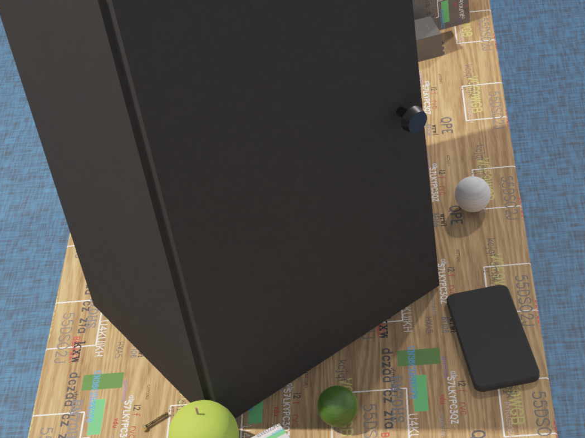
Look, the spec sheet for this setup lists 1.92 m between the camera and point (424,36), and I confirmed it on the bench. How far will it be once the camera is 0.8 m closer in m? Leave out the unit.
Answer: 1.12
